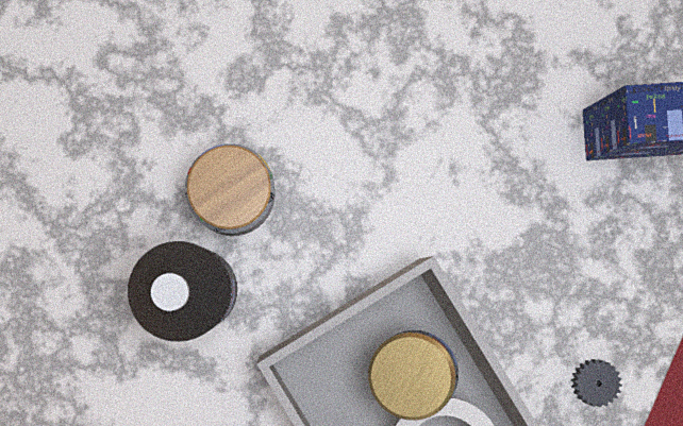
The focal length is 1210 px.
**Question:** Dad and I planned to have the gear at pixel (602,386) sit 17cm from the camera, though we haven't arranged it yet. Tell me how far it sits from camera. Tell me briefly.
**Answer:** Relative to the camera, the gear at pixel (602,386) sits at a depth of 127.5cm.

